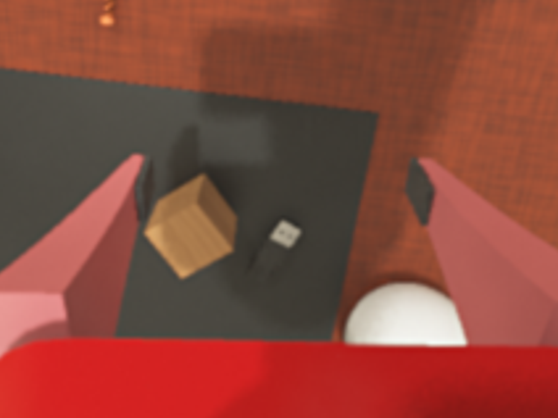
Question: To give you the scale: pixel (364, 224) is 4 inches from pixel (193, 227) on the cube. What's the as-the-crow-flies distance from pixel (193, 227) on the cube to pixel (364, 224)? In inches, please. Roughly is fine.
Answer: 4

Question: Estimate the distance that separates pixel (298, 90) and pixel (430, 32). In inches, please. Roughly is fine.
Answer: 3

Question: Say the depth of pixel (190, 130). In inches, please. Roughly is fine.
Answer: 11

